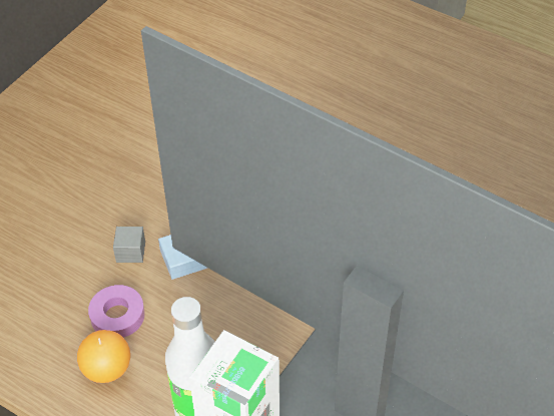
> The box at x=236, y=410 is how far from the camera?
102.7 cm
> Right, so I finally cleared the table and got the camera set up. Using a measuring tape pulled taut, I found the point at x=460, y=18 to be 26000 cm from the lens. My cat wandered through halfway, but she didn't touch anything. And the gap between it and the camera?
Roughly 296.6 cm. The 26000 cm figure must have the wrong number or unit.
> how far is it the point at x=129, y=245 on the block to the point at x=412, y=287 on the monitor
48.3 cm
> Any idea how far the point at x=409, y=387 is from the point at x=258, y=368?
28.2 cm
